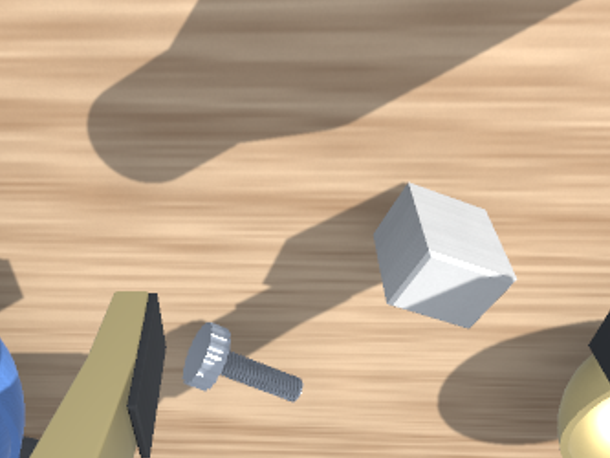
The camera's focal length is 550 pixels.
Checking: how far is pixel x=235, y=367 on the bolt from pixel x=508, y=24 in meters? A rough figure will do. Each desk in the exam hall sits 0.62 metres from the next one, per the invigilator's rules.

0.14 metres

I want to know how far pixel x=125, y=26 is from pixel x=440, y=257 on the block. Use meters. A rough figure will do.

0.1 metres

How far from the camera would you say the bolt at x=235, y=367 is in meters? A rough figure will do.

0.2 metres

